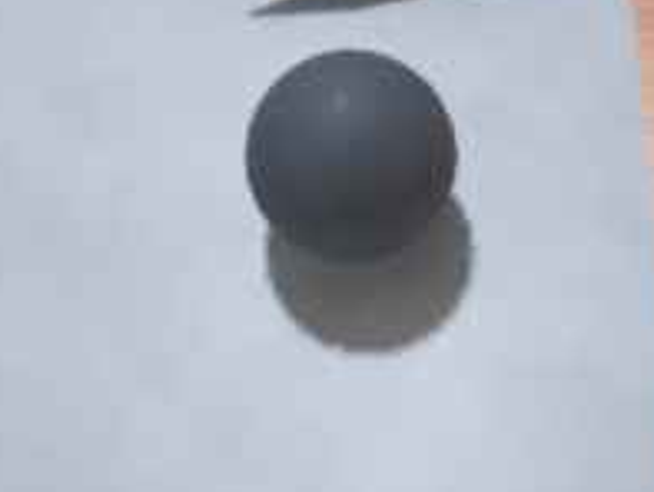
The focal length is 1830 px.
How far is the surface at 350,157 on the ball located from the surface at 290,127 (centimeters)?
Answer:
1.3 centimetres
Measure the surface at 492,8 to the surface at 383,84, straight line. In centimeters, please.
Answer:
6.5 centimetres
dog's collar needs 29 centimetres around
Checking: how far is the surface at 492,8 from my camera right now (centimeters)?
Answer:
40.9 centimetres
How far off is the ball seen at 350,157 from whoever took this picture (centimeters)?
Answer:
34.8 centimetres
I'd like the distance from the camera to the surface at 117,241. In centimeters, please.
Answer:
39 centimetres
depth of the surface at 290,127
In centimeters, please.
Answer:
35.2 centimetres
